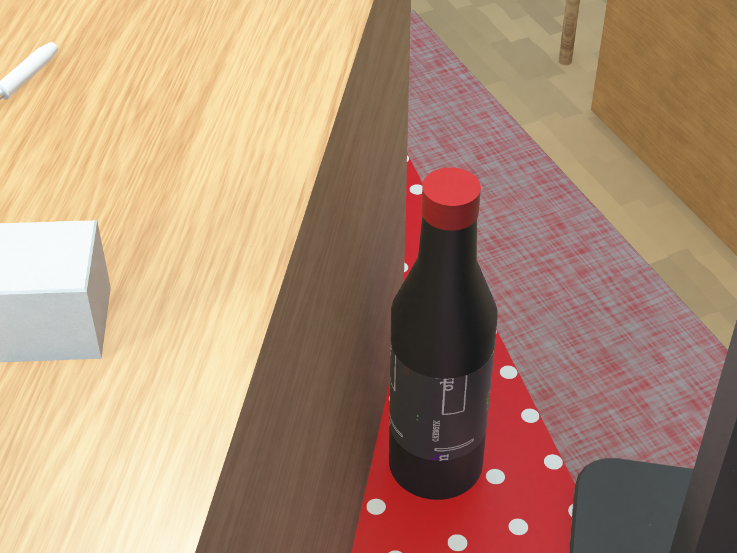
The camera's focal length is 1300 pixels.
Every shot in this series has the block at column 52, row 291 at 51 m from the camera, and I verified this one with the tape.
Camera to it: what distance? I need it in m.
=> I think there's been a mix-up: it looks like 0.414 m, not 51 m.
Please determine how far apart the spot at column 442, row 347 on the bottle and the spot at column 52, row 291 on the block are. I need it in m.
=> 0.329 m
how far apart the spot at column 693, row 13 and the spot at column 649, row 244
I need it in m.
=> 0.414 m
